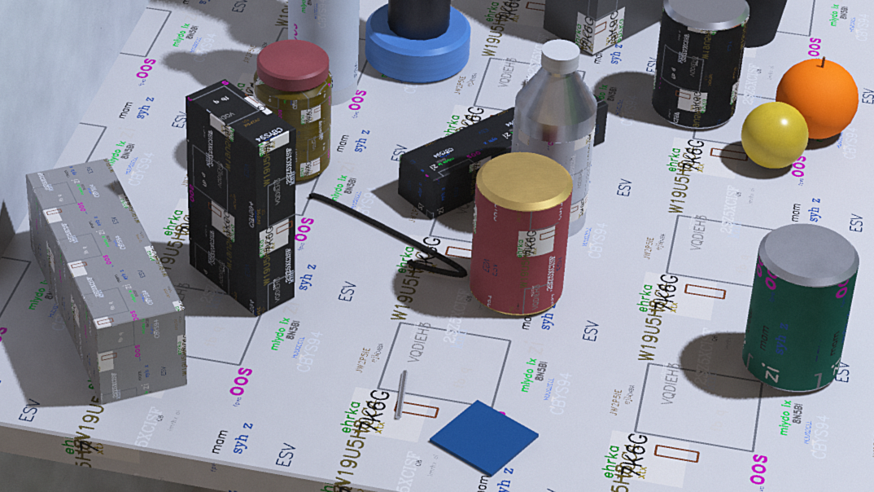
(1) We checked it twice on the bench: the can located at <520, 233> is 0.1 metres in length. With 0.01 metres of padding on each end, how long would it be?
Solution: 0.12 metres
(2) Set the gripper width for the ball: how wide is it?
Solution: 0.04 metres
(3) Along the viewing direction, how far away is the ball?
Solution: 1.53 metres
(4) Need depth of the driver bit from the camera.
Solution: 1.36 metres
